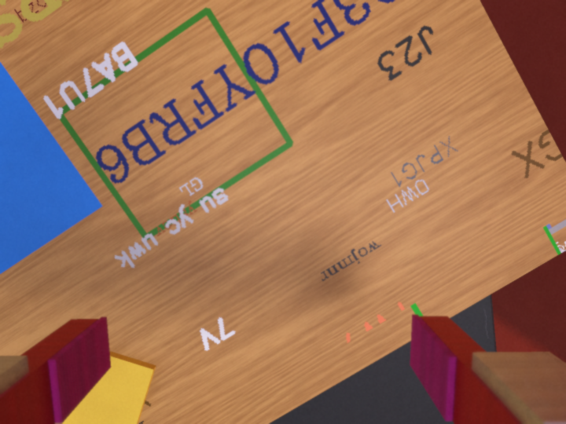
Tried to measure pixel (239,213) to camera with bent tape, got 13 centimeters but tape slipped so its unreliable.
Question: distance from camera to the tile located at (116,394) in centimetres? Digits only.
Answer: 16.9

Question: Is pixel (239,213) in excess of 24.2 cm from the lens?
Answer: No.

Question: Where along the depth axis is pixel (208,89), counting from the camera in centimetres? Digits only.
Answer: 15.4

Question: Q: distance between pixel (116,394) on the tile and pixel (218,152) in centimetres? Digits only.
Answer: 13.2

